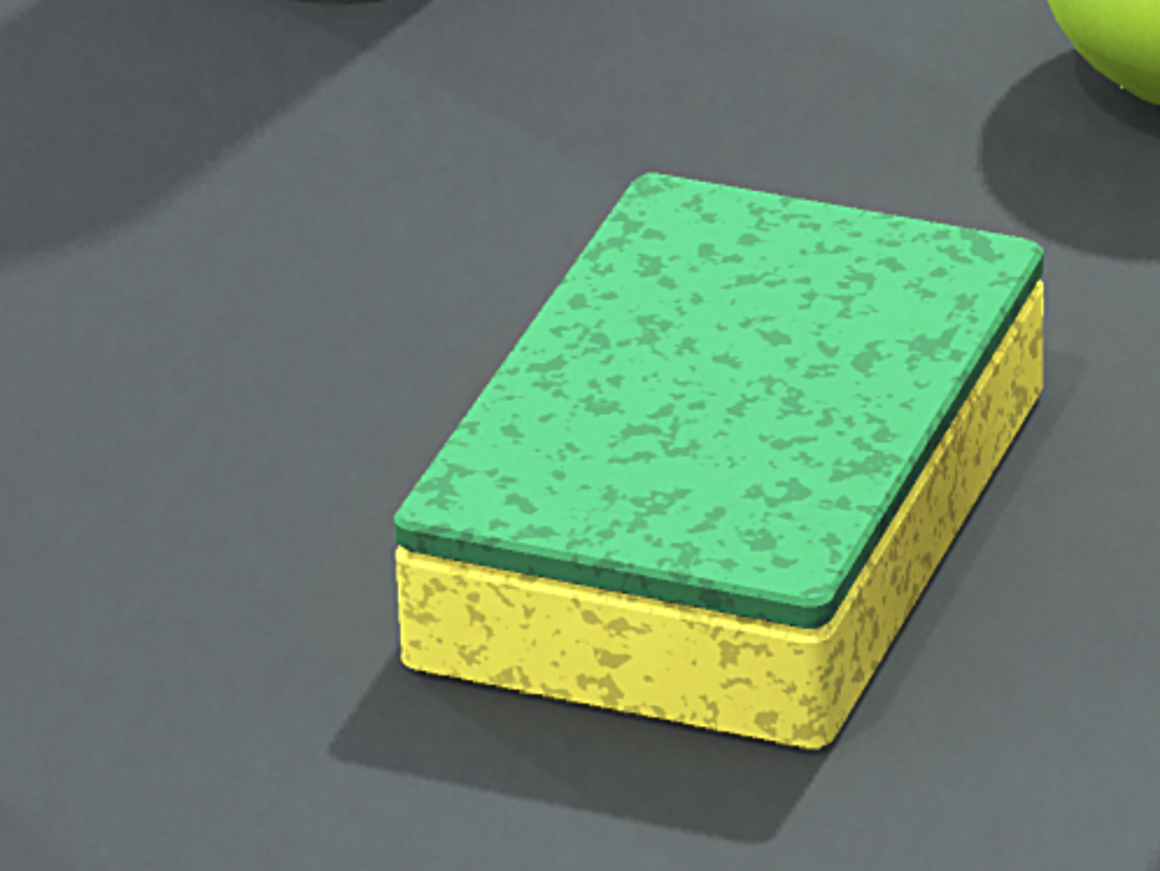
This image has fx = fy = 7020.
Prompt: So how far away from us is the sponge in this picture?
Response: Approx. 44.8 in

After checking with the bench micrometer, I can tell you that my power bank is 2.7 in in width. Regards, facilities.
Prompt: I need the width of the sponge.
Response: Approx. 3.4 in

